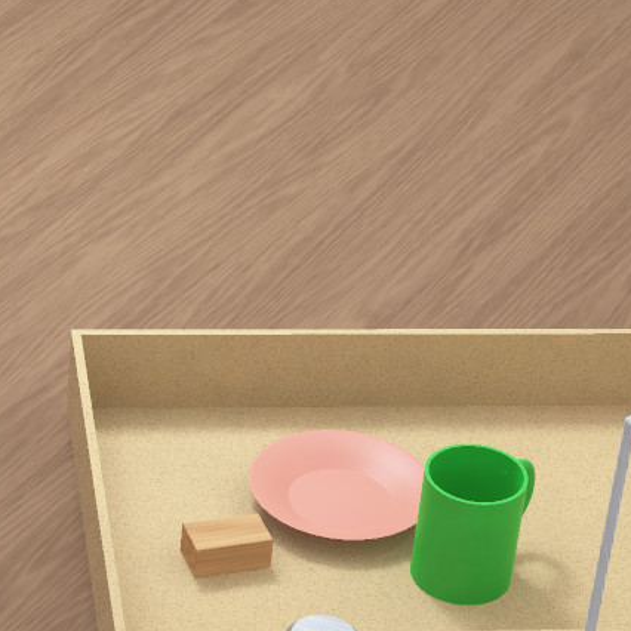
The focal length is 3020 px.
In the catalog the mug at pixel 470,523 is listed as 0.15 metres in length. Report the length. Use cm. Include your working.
Physical size = 15.0 cm, as given
So the length is 15.0 cm.
